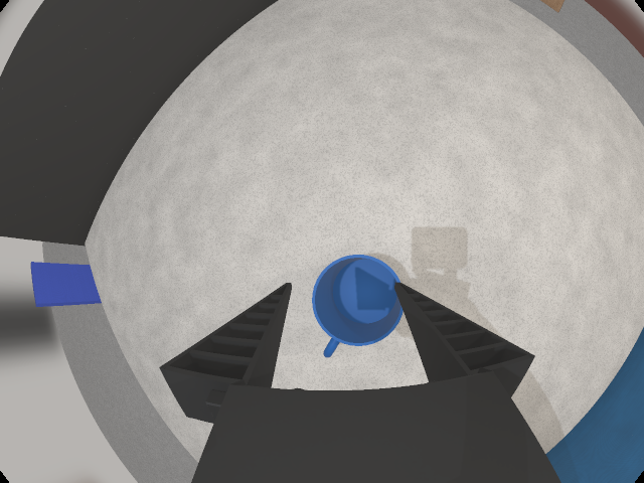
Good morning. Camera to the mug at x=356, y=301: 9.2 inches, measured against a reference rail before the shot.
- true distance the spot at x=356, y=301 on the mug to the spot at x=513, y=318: 6.7 inches
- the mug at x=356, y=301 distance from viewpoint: 9.2 inches
